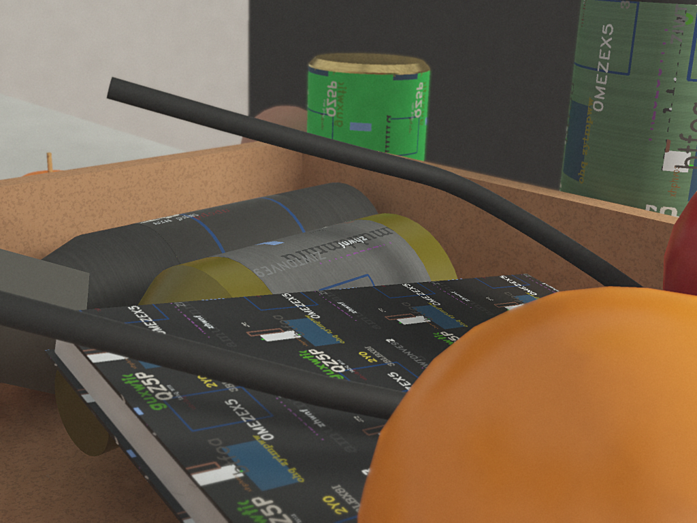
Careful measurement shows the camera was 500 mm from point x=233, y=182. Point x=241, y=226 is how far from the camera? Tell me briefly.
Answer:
It's 418 mm away.
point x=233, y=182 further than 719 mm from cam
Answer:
No.
